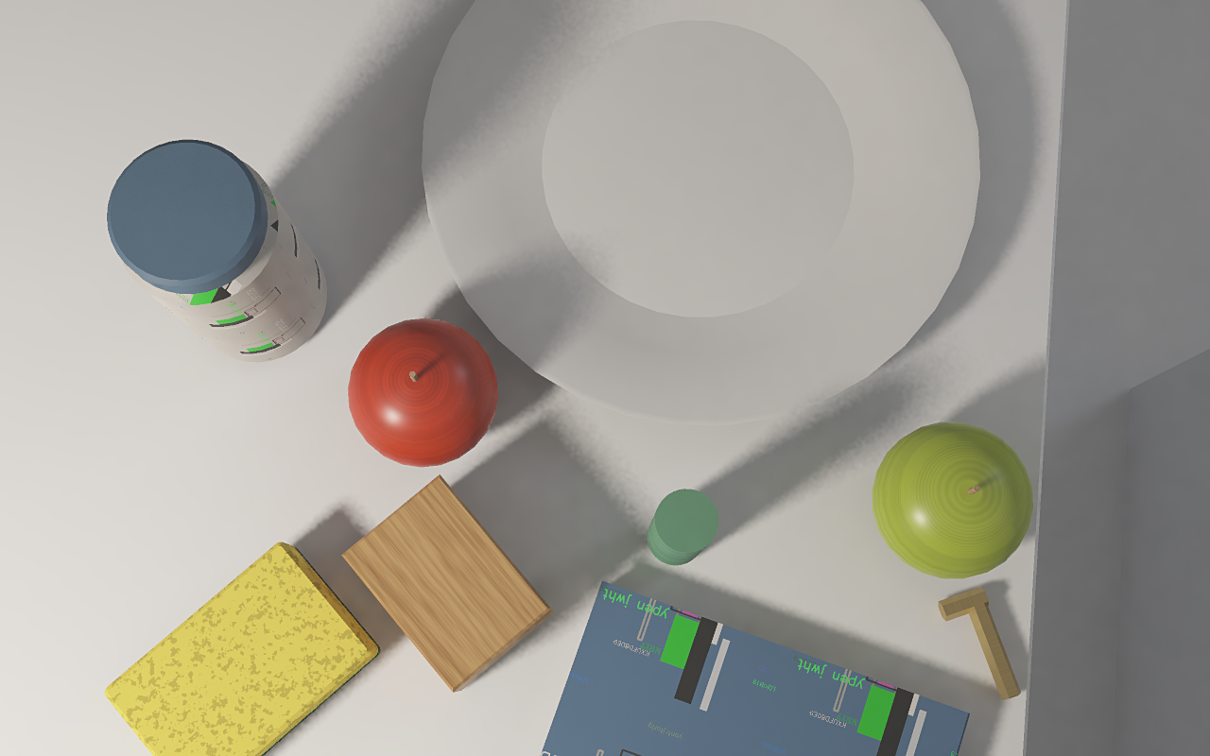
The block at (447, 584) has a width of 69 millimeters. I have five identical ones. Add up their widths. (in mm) 345 millimeters
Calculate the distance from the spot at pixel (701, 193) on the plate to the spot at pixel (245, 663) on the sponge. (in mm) 389 millimeters
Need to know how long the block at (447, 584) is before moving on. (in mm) 98 millimeters
